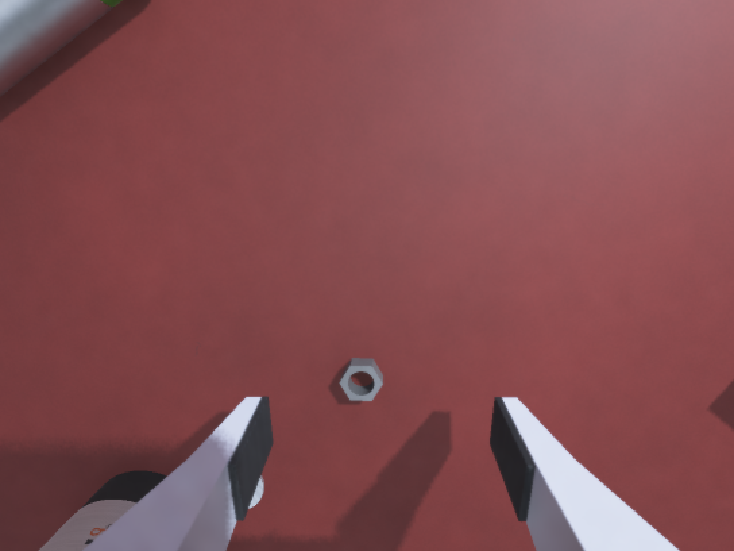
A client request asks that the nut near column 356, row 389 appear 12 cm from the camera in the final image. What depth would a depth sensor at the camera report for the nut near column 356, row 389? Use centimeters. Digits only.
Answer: 13.6
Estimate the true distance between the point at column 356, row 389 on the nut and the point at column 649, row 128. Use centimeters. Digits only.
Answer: 12.3
